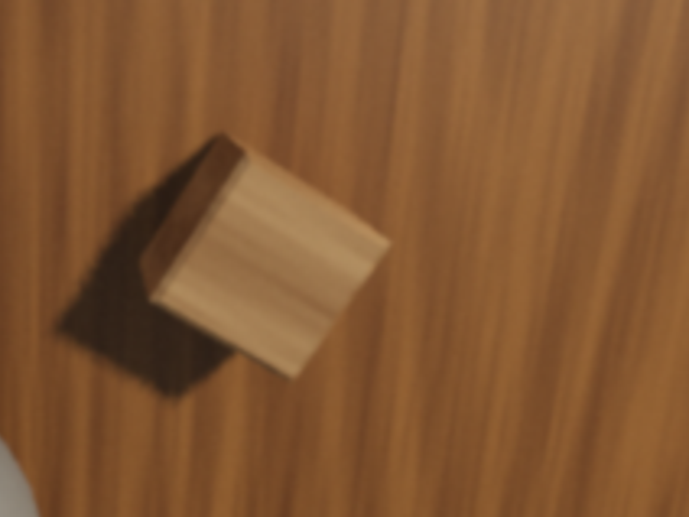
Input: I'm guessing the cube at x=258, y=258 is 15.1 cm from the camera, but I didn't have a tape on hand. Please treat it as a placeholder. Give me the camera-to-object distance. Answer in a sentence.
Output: The z-distance from the camera to the cube at x=258, y=258 is 14.8 cm.
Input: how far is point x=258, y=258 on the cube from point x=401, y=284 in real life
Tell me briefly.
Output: Point x=258, y=258 on the cube and point x=401, y=284 are 4.1 cm apart.
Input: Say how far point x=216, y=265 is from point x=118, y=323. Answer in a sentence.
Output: The vector from point x=216, y=265 to point x=118, y=323 has a length of 3.3 cm.
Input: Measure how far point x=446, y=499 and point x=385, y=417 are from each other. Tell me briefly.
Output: The distance from point x=446, y=499 to point x=385, y=417 is 2.1 cm.
